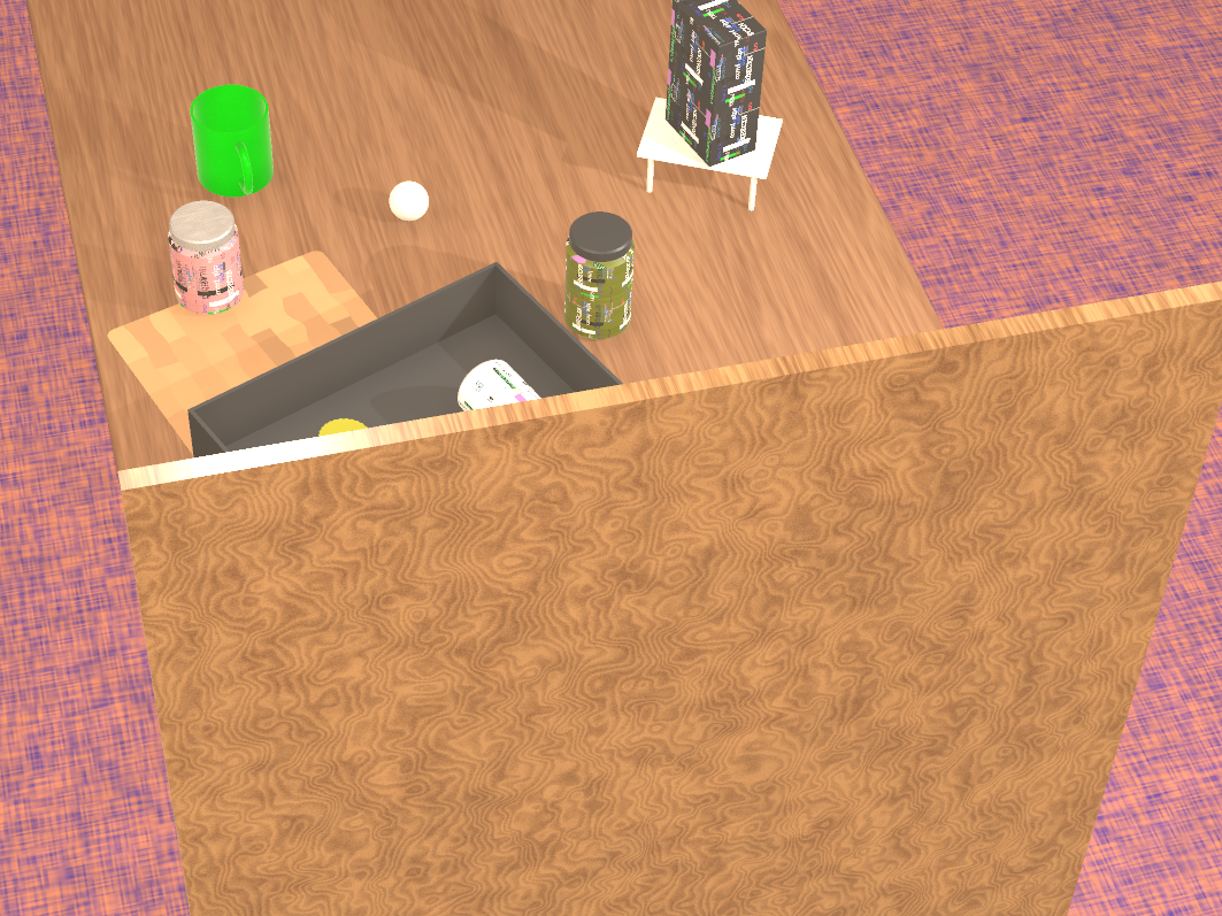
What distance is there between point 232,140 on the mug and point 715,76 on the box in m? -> Somewhere around 0.54 metres.
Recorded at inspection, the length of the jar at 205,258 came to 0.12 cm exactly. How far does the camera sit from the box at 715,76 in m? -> It's 2.77 metres away.
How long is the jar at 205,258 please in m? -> That 0.12 cm doesn't fit this picture. I'd estimate 0.12 metres.
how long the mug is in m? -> 0.13 metres.
